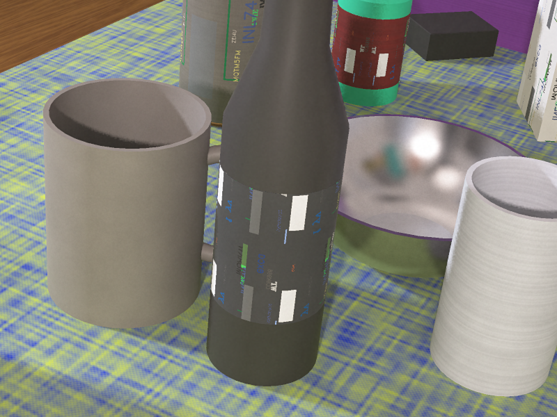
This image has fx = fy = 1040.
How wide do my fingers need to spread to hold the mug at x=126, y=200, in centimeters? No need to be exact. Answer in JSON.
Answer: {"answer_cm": 8}
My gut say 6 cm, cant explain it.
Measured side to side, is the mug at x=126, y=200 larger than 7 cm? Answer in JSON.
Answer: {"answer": true}
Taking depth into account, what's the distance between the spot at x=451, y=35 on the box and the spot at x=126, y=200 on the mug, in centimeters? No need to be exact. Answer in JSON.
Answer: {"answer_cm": 49}
